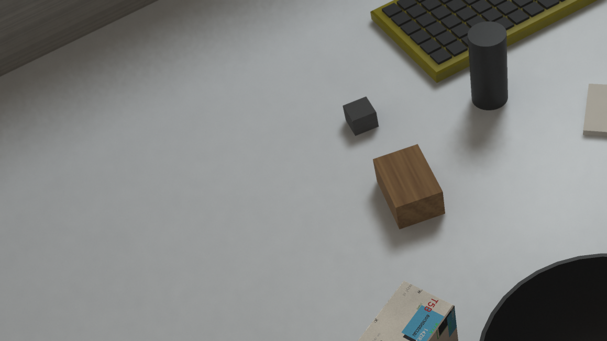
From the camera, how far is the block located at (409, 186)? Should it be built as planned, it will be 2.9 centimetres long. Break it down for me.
True size ≈ 6.8 cm
Endpoints: (394, 152), (425, 219)
Size in the image = √((425 − 394)² + (219 − 152)²) = 74 px
Focal length ≈ 910 px
Depth = focal length × true size ÷ size in the image = 910 × 6.8 ÷ 74 = 83.6 cm
